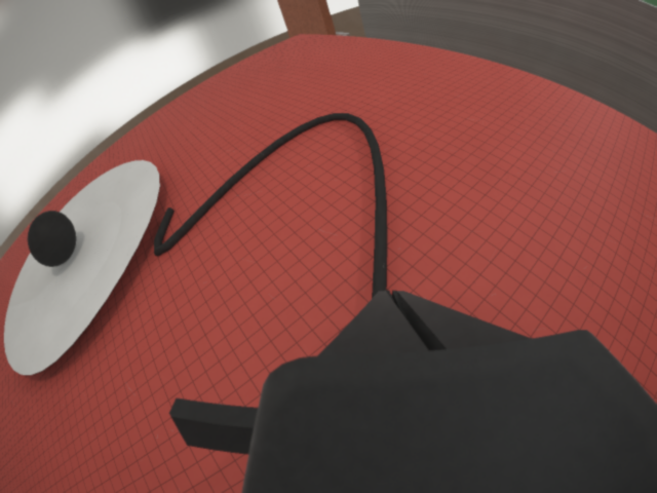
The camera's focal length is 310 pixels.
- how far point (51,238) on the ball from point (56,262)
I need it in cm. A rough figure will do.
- 3 cm
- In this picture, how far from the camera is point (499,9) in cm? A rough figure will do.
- 34 cm
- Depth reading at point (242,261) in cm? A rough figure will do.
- 18 cm
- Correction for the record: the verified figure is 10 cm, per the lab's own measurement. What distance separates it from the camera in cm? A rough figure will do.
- 10 cm
